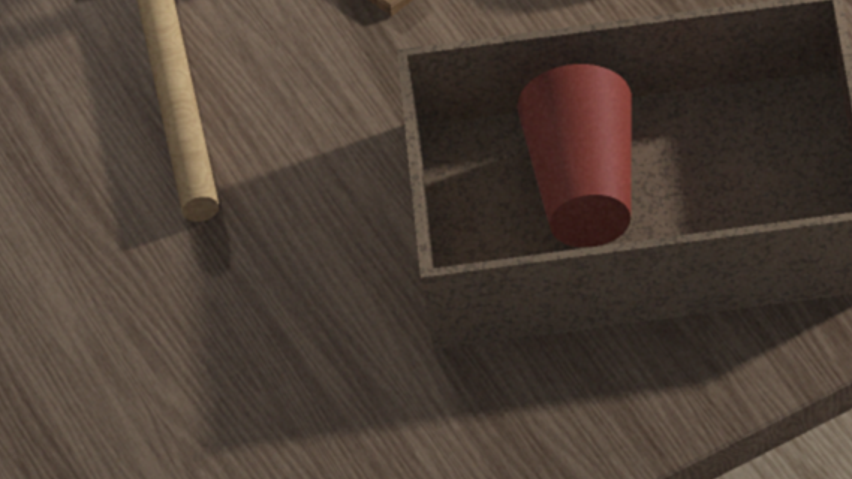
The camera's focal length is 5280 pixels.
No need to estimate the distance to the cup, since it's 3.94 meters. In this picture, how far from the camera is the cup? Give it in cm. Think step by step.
Depth ≈ 394.0 cm, as given
So the depth is 394.0 cm.
